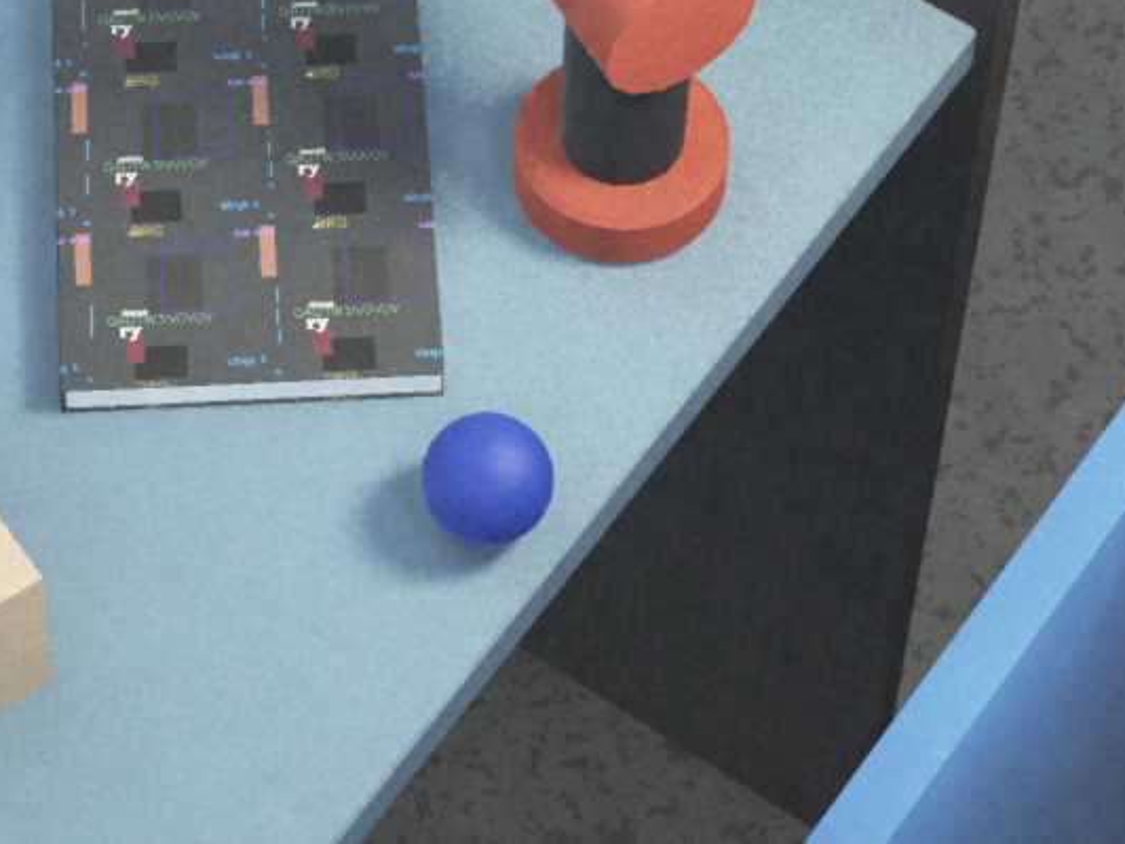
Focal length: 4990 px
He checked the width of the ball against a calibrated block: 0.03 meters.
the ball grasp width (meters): 0.03
